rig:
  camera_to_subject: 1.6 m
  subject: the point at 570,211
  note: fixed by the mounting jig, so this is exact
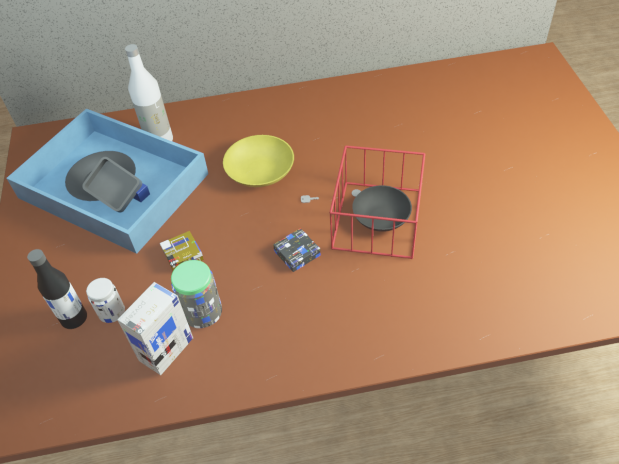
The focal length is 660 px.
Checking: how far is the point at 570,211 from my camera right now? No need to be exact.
1.6 m
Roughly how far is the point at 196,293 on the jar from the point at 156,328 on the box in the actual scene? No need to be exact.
about 0.1 m
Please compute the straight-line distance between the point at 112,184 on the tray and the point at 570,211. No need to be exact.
about 1.1 m
